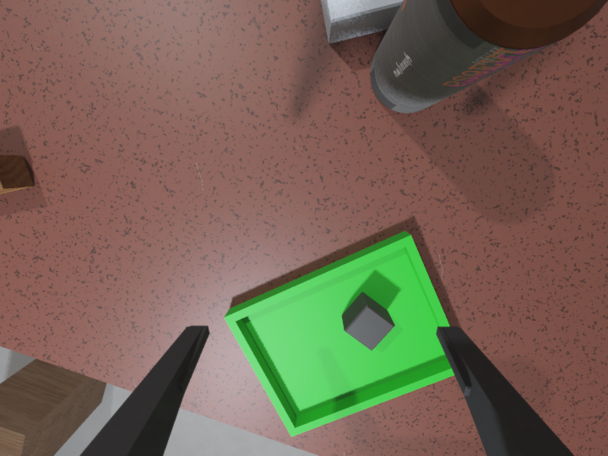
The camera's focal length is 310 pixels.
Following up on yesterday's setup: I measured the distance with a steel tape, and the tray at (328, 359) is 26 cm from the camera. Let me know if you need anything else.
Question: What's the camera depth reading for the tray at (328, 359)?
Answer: 26 cm

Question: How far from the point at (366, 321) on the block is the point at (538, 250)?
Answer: 14.3 cm

